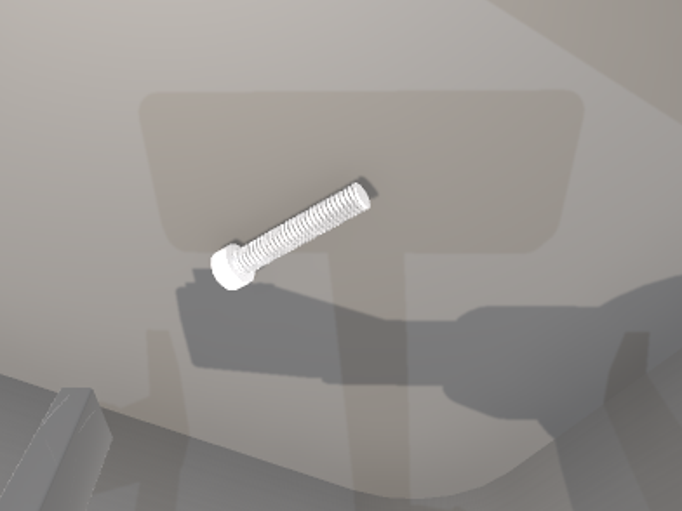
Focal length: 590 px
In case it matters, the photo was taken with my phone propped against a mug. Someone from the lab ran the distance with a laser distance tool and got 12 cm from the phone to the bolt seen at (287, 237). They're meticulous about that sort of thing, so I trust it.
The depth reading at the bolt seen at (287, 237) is 12 cm.
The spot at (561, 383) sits 15.7 cm from the camera.
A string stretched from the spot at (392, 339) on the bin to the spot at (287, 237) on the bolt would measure 4.5 cm.
